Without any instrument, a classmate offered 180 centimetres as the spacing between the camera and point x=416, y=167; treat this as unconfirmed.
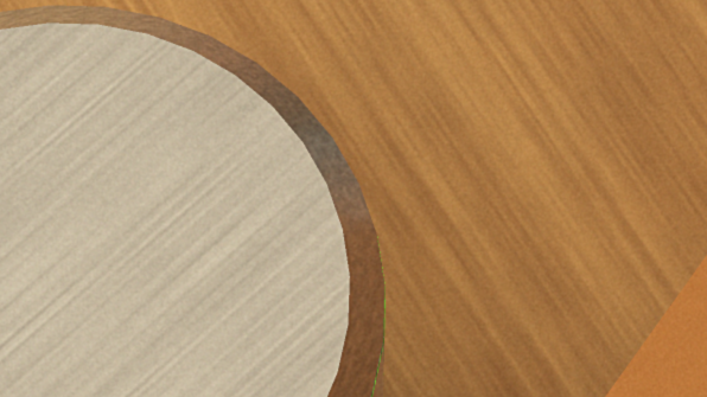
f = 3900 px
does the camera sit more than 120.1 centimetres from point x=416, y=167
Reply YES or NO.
NO
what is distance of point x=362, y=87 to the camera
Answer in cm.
56.6
